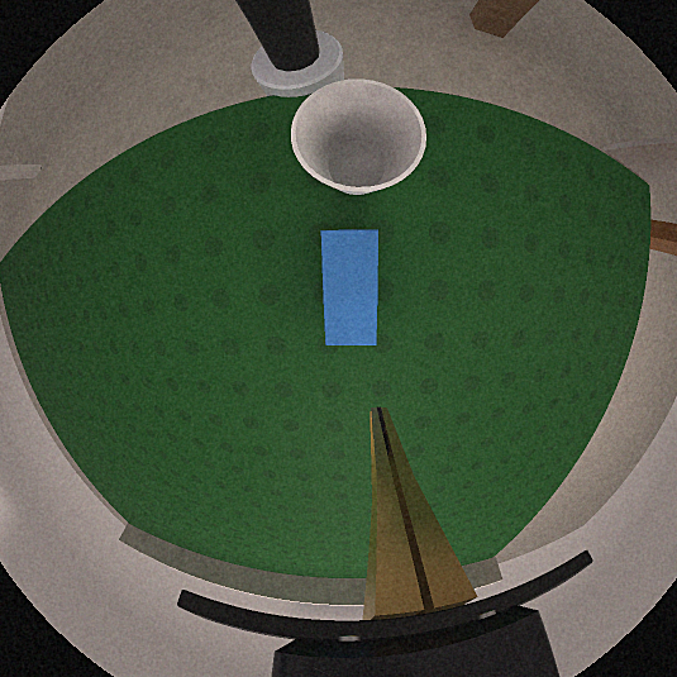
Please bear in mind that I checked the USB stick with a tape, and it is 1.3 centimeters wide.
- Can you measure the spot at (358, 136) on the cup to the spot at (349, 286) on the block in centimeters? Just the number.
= 13.8
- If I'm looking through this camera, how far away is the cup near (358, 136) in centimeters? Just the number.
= 17.4
